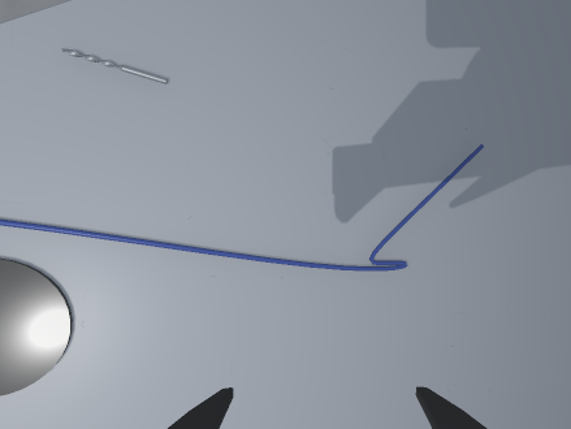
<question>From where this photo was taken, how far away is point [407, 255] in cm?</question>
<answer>29.8 centimeters.</answer>
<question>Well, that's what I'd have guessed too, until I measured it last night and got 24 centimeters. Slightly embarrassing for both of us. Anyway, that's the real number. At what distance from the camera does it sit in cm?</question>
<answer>24 centimeters.</answer>
